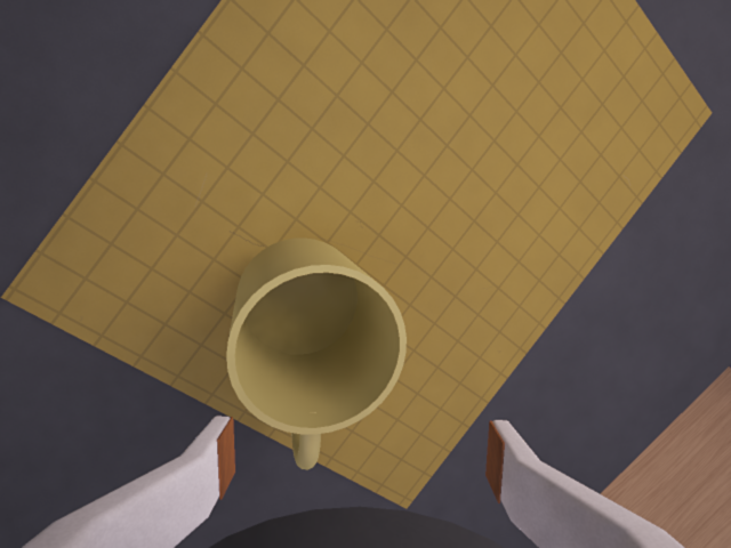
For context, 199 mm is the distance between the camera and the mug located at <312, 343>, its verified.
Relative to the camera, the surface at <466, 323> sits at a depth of 223 mm.
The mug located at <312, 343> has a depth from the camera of 199 mm.
